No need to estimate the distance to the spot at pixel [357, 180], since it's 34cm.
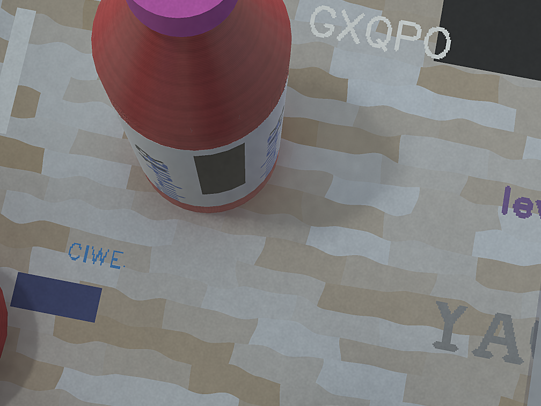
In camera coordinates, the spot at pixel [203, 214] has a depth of 33.7cm.
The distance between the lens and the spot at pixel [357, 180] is 34cm.
